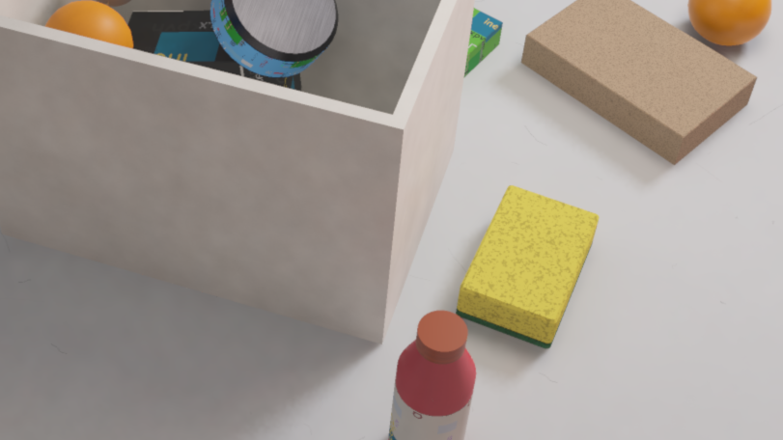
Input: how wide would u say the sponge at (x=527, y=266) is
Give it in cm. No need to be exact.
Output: 7
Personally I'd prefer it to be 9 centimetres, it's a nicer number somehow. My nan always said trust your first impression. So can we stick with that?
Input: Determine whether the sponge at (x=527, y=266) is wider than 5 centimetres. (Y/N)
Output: Y
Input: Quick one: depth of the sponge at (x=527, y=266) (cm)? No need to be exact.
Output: 96
